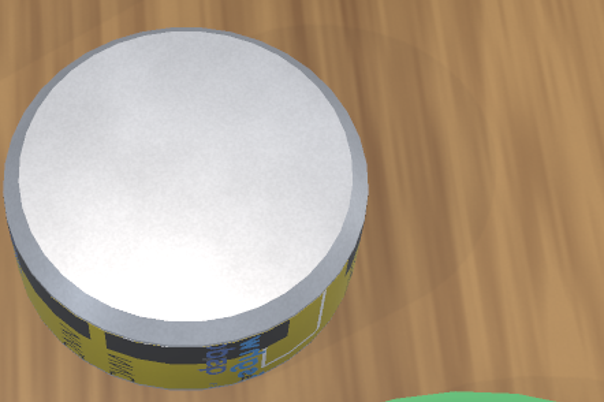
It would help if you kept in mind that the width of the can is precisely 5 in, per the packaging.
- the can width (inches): 5
